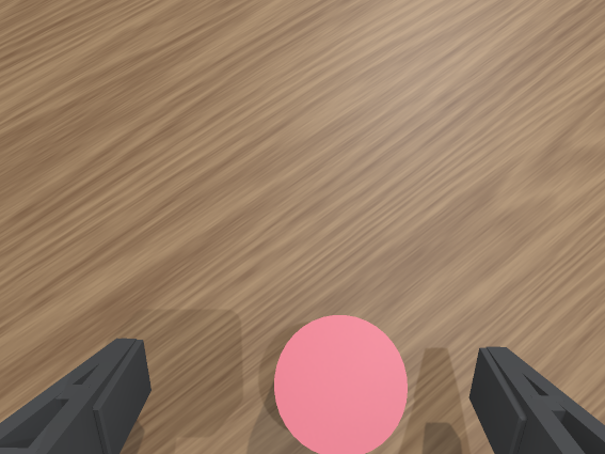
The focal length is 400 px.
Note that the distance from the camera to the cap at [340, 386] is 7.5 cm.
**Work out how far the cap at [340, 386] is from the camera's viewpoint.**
7.5 cm

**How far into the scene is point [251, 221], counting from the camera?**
10.5 cm

